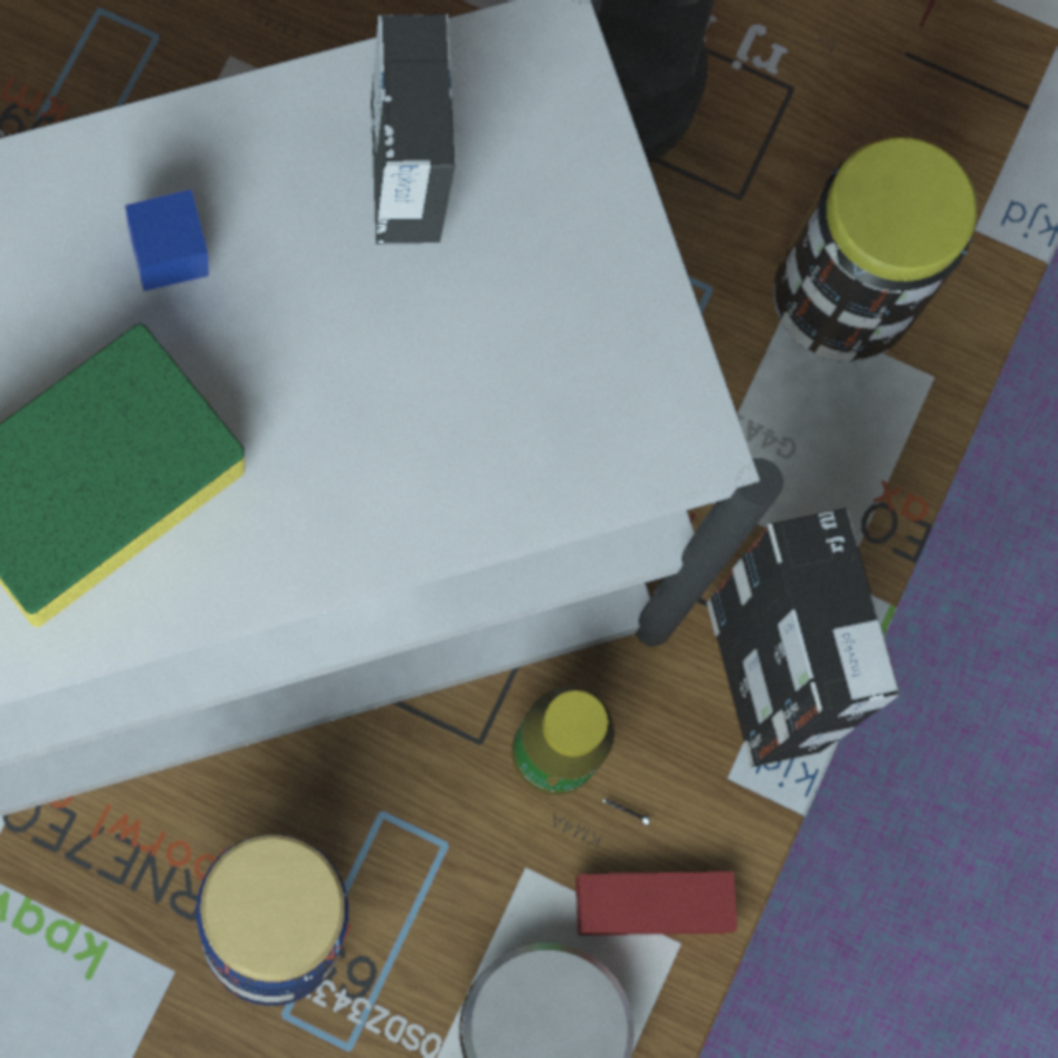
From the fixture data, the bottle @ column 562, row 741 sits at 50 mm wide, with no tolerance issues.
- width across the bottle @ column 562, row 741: 50 mm
